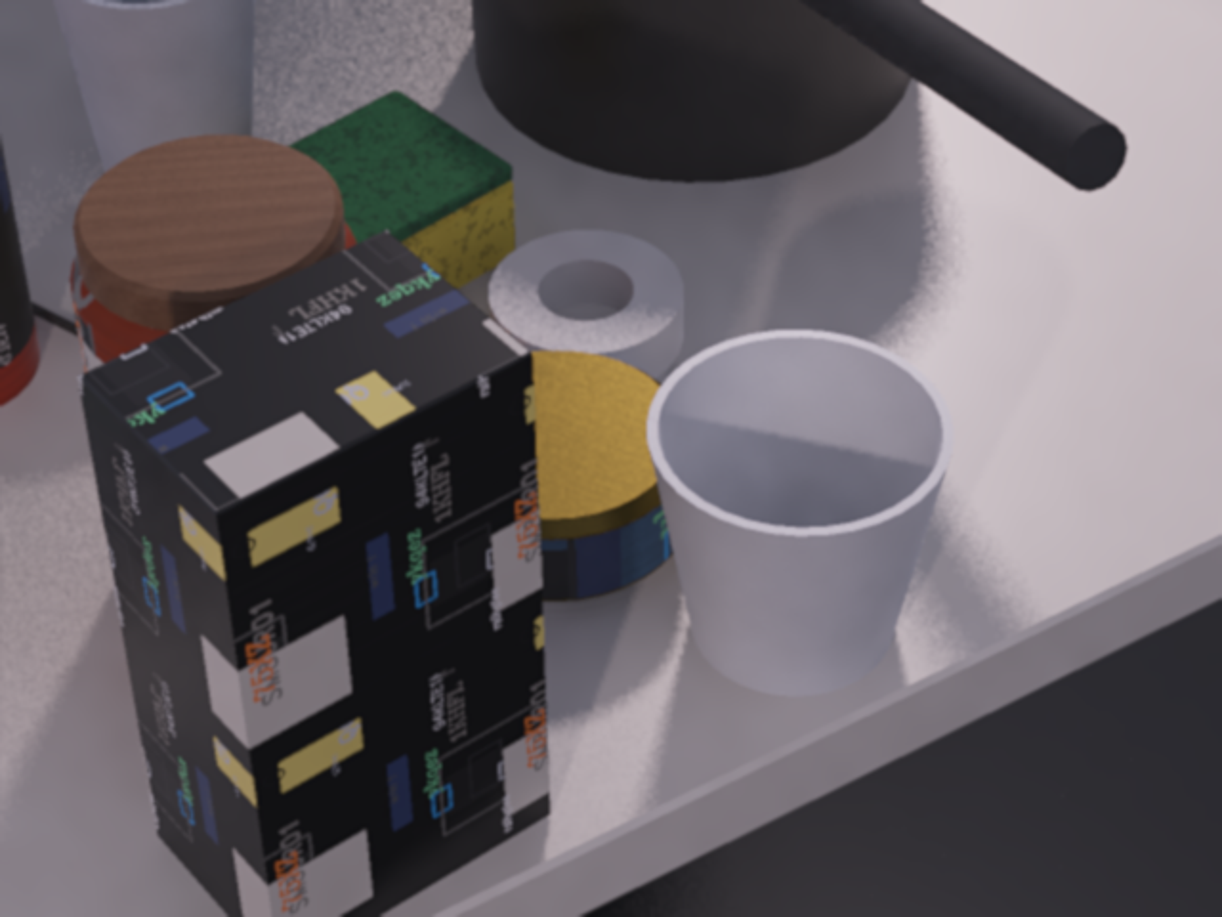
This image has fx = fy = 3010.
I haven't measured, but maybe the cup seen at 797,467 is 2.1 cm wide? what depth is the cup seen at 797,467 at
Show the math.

Actual size: about 8.0 cm
Edge pixels: (654, 465), (919, 551)
Size in the image = sqrt((919 - 654)^2 + (551 - 465)^2) = 279 px
Distance from the camera = focal length * actual size / size in the image = 3010 * 8.0 / 279 = 86.3 cm
